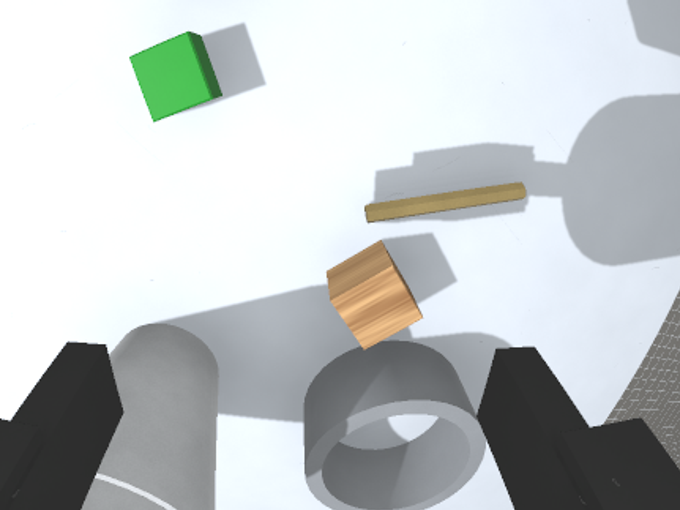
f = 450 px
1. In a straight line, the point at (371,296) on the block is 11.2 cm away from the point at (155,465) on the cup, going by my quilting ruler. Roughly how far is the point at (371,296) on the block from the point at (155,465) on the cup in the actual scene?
The stated value is 11.2 cm.
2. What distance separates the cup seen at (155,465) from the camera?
That's 13.7 cm.
